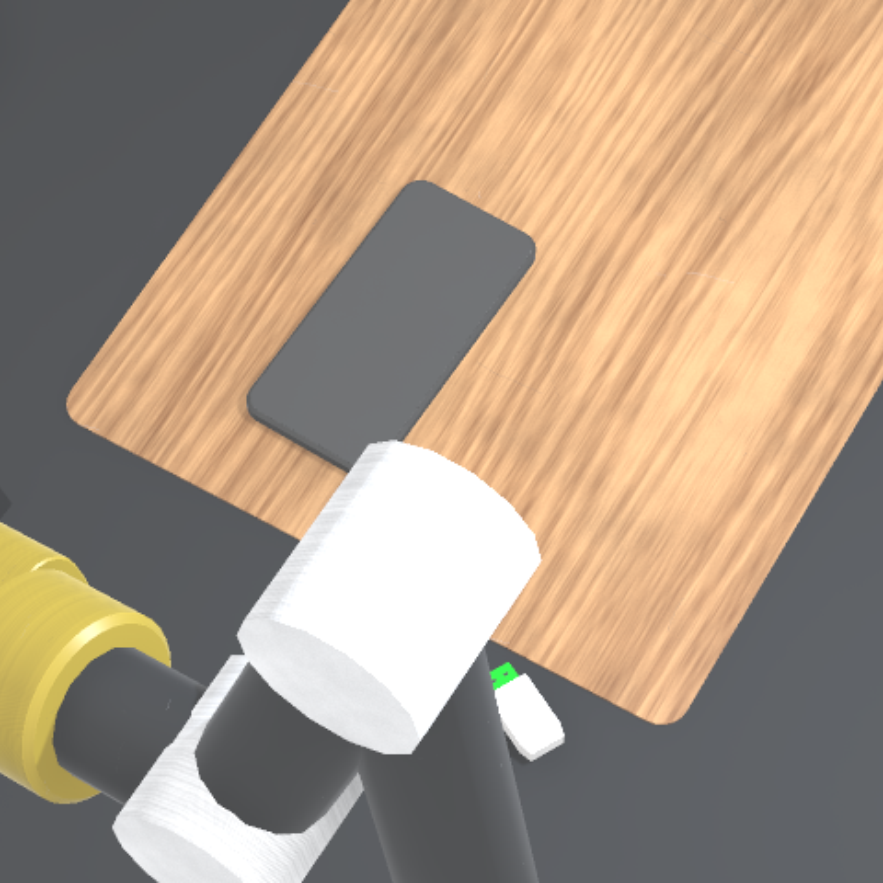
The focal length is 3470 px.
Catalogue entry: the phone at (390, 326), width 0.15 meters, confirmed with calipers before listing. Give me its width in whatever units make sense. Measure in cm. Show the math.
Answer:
Actual size = 15.0 cm (your figure)
Answer: 15.0 cm
